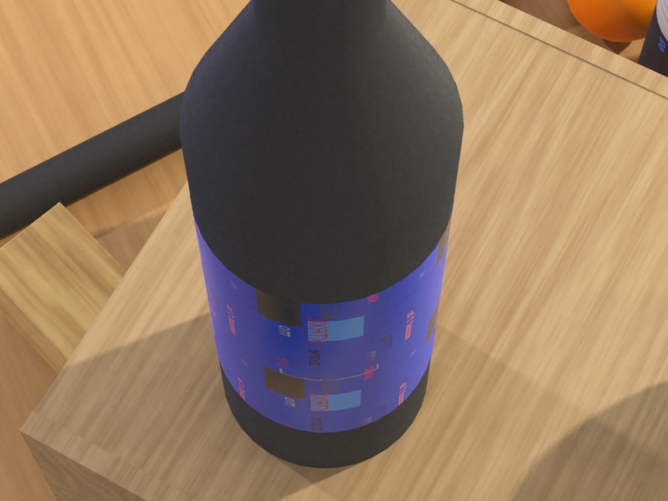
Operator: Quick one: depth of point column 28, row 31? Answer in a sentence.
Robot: Point column 28, row 31 has a depth from the camera of 908 mm.
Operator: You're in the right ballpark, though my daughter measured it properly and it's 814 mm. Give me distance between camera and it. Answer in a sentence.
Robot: Point column 28, row 31 is at a depth of 814 mm.
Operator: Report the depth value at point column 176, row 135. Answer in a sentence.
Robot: Point column 176, row 135 has a depth from the camera of 769 mm.
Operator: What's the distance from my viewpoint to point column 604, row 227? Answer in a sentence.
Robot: Point column 604, row 227 is at a depth of 570 mm.
